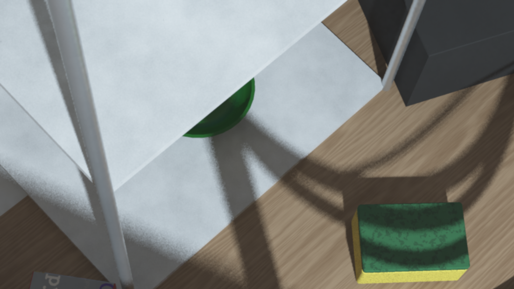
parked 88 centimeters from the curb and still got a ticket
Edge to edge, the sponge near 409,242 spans 6.6 centimeters.
